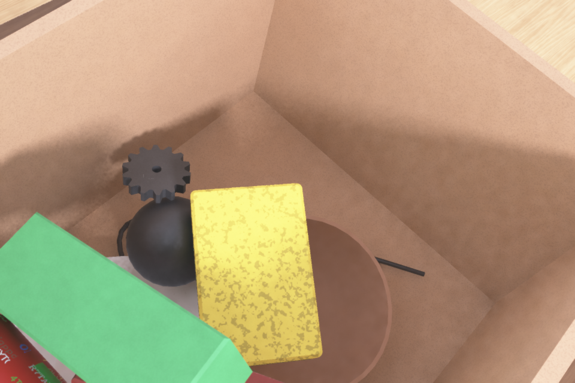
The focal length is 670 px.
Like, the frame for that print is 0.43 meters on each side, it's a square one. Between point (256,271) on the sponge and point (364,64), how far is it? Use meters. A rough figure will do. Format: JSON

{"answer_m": 0.18}

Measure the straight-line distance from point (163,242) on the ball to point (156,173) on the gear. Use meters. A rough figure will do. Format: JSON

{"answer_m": 0.05}

